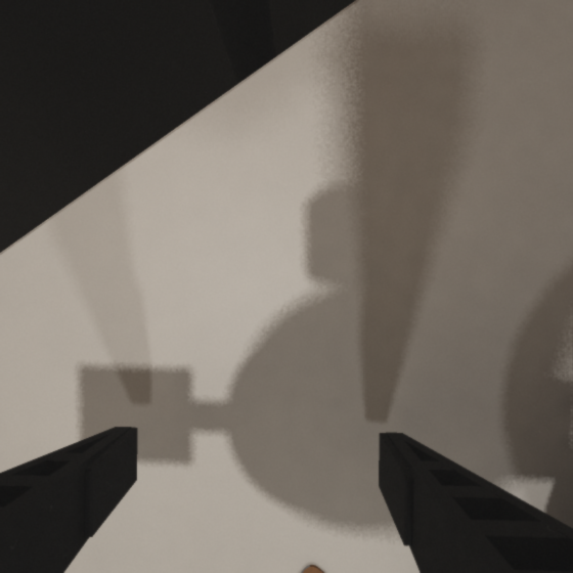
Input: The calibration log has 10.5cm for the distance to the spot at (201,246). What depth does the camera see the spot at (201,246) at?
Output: 10.5cm
